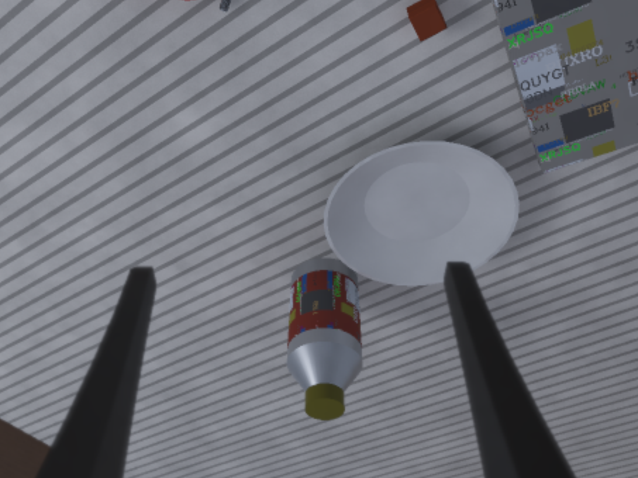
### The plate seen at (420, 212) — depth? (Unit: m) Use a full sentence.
The z-distance from the camera to the plate seen at (420, 212) is 0.497 metres.

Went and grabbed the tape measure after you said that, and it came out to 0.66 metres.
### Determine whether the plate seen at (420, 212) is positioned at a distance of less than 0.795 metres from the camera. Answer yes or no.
yes

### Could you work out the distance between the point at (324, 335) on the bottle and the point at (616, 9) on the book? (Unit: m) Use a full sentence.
Between the point at (324, 335) on the bottle and the point at (616, 9) on the book, the distance is 0.39 metres.

